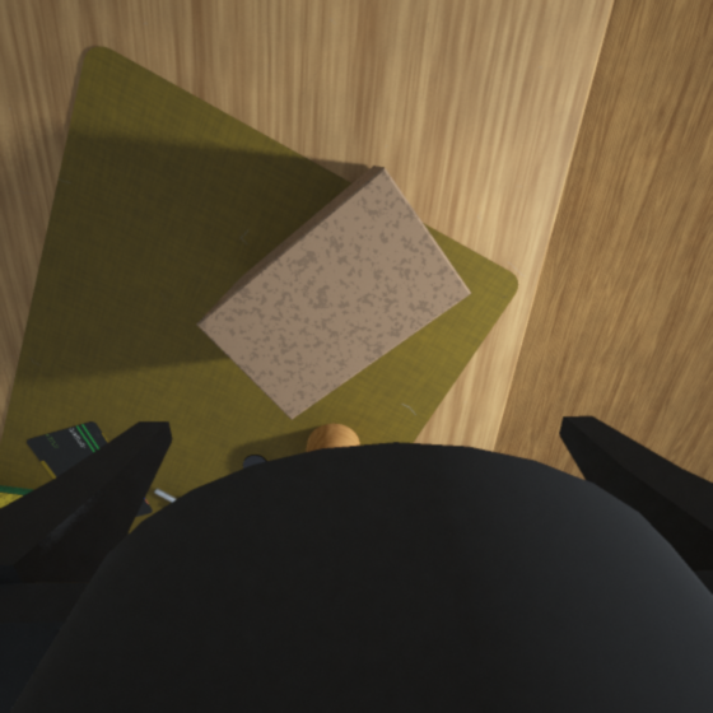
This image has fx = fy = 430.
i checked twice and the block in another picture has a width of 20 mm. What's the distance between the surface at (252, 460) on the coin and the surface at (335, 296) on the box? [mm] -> Approx. 178 mm.
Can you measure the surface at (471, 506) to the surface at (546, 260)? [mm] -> Approx. 957 mm.
